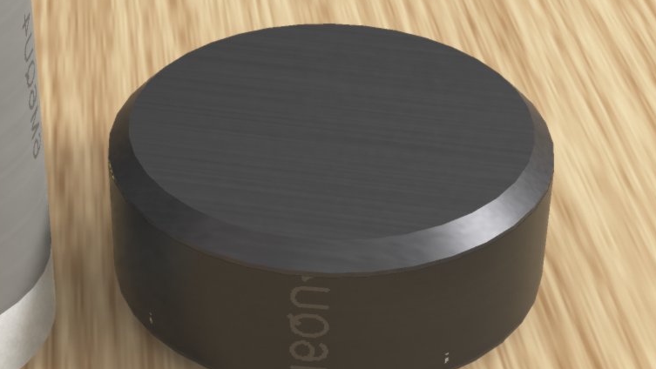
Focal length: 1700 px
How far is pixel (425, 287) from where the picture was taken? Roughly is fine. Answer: 12 inches
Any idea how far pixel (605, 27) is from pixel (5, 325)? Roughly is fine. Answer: 7 inches
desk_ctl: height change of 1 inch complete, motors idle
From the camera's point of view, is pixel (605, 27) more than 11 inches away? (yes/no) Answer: yes
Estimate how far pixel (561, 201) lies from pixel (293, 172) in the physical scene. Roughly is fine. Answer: 3 inches
